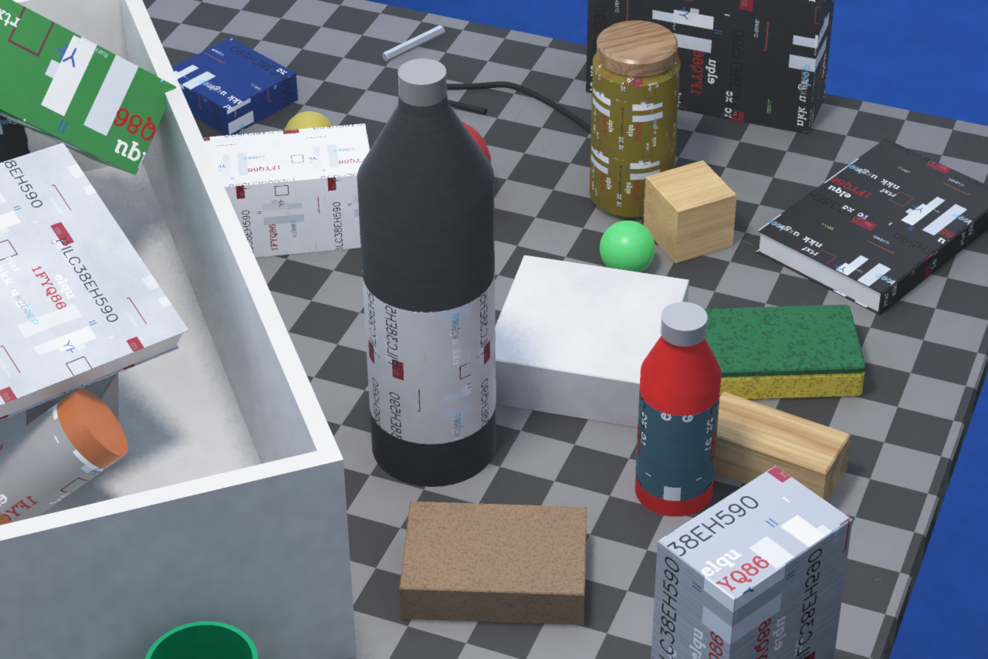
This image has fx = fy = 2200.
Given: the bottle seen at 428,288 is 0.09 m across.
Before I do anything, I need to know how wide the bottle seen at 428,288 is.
The bottle seen at 428,288 has a width of 0.09 m.
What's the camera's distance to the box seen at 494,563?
The box seen at 494,563 is at a depth of 1.49 m.
